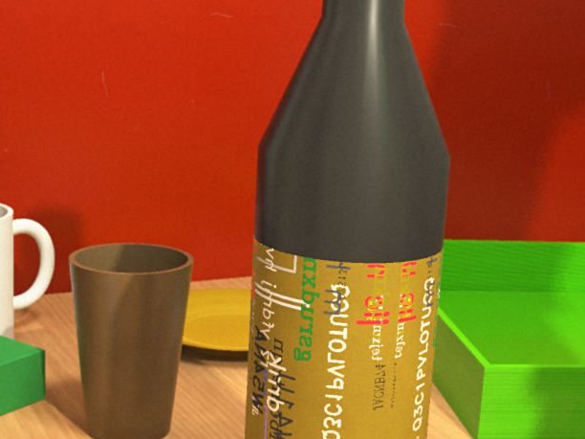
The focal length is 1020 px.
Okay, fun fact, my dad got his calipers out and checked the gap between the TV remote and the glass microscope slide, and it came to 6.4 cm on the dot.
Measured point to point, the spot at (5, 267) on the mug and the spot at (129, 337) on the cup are 17.2 cm apart.
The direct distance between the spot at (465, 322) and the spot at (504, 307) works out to 6.2 cm.
